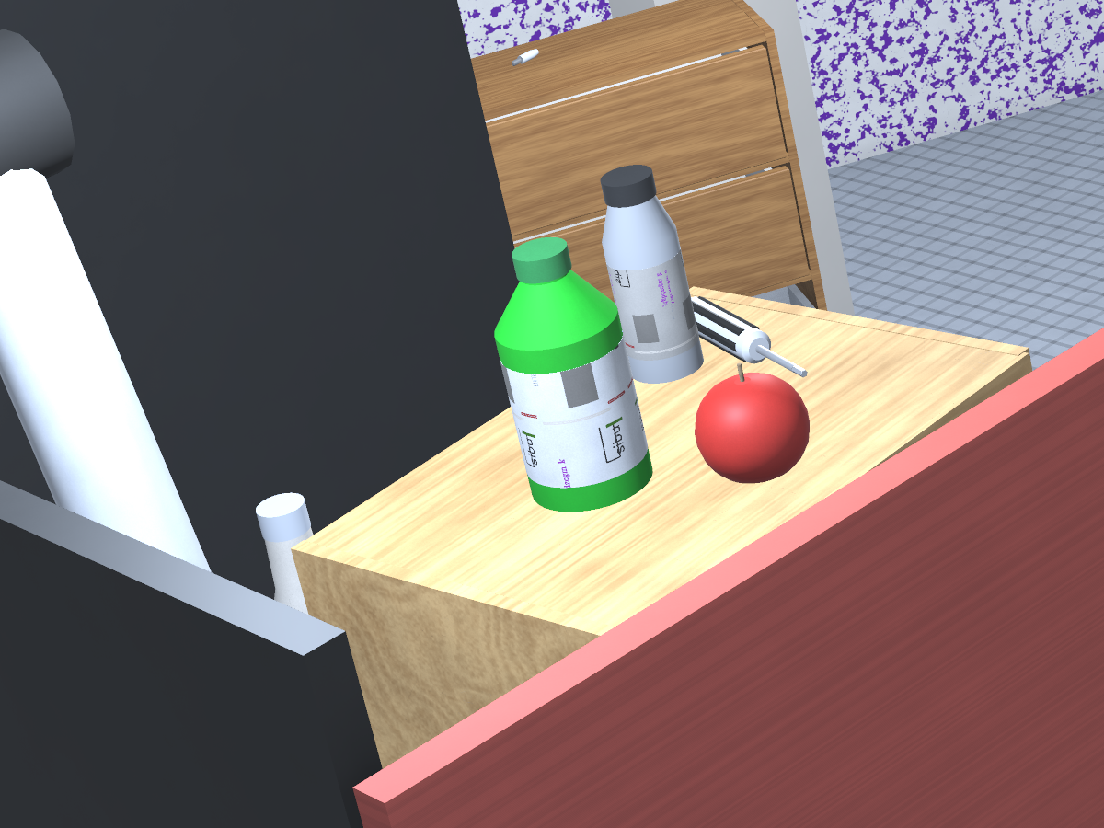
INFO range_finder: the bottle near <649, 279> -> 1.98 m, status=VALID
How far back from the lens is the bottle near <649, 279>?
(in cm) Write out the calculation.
Depth = 198.0 cm (your figure)
So the depth is 198.0 cm.
